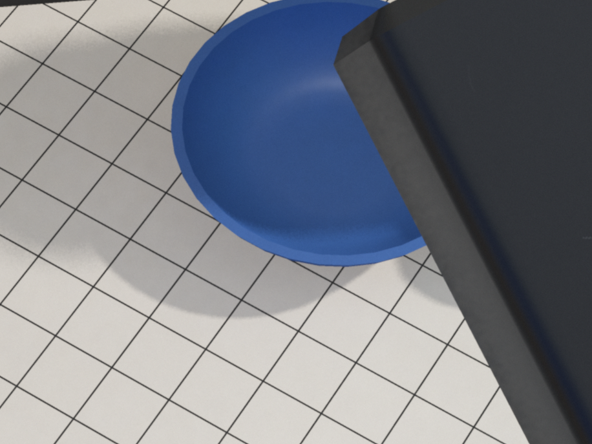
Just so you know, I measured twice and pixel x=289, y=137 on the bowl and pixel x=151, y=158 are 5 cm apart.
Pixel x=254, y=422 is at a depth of 77 cm.
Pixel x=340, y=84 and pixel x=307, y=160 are 4 cm apart.
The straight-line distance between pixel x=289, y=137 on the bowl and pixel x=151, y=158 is 5 cm.
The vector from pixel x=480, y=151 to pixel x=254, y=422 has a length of 46 cm.
